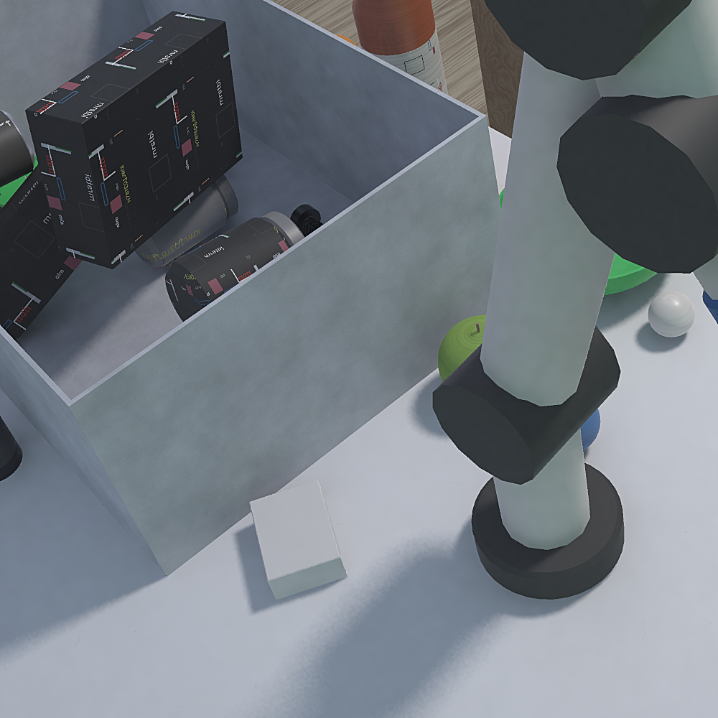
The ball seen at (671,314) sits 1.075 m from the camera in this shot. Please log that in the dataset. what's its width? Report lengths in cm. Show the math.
Distance from the camera ≈ 107.5 cm (given)
Edges: (647, 314), (694, 314)
Size in pixels = 694 − 647 = 47 px
Focal length ≈ 1250 px
True size = distance from the camera × size in pixels / focal length = 107.5 × 47 / 1250 = 4.0 cm
